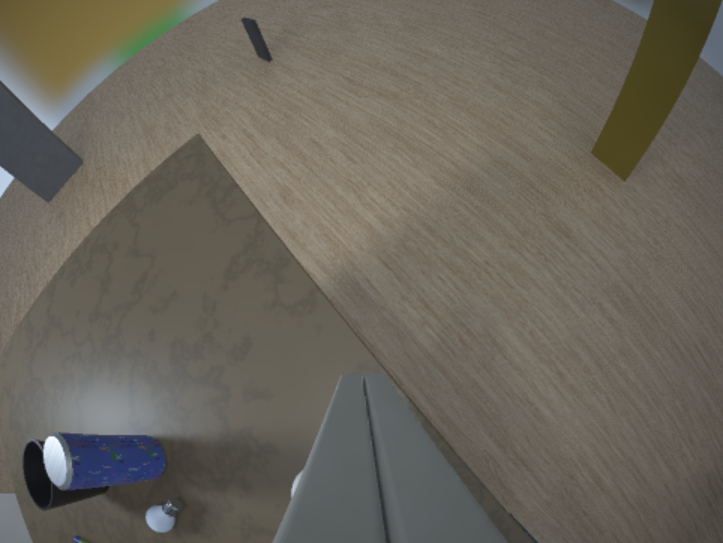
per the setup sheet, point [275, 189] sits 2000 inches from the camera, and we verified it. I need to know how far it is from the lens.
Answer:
I think there's been a mix-up: it looks like 47.5 inches, not 2000 inches.
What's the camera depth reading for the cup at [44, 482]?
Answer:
approx. 7.4 inches
